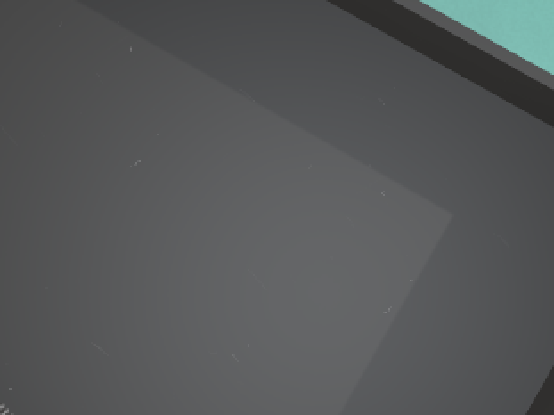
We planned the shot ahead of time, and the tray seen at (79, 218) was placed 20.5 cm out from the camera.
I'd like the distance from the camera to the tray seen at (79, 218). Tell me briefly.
The z-distance from the camera to the tray seen at (79, 218) is 20.5 cm.
